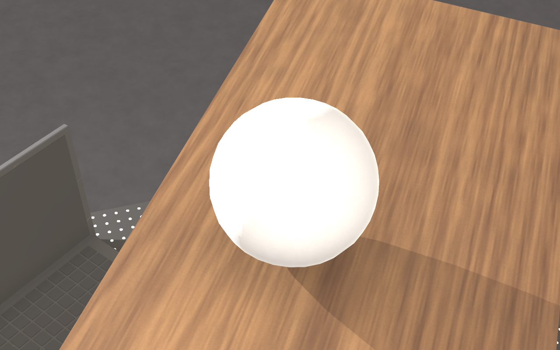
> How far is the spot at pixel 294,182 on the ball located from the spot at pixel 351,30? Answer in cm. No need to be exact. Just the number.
19
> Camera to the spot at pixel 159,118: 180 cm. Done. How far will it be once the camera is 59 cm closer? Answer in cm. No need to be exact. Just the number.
121
